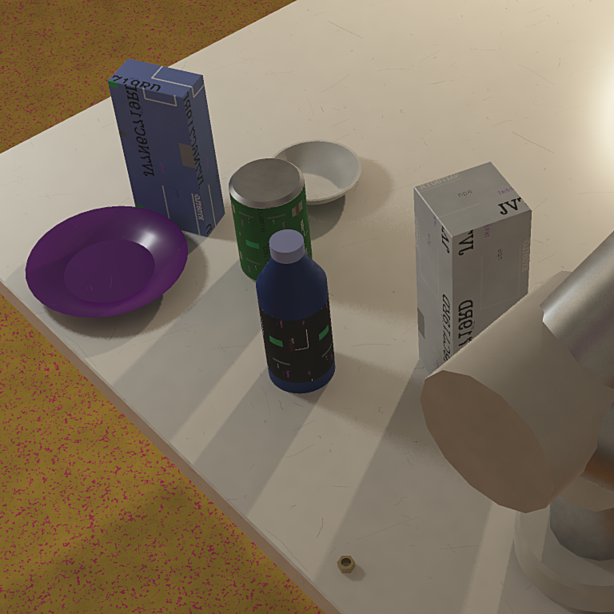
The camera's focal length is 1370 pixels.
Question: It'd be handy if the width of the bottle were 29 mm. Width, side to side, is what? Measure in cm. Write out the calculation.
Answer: Distance ≈ 122.3 cm
Edge pixels: (259, 315), (329, 307)
Span in the image = √((329 − 259)² + (315 − 307)²) = 70 px
Actual span = distance × span in the image ÷ focal length = 122.3 × 70 ÷ 1370 = 6.2 cm
